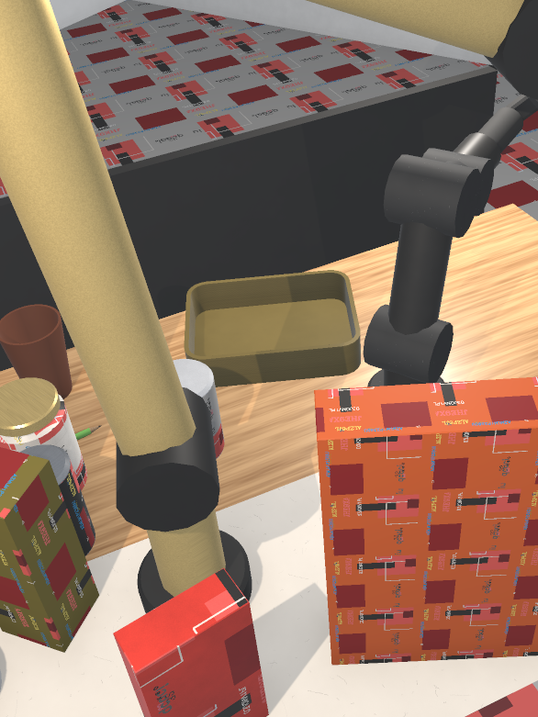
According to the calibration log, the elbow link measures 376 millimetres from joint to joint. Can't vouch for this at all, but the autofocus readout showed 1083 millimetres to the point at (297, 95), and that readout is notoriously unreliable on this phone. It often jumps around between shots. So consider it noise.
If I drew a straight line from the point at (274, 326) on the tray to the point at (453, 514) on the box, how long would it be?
About 551 millimetres apart.
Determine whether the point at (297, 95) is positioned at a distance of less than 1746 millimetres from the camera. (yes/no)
No
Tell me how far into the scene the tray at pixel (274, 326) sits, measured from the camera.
Somewhere near 1128 millimetres.
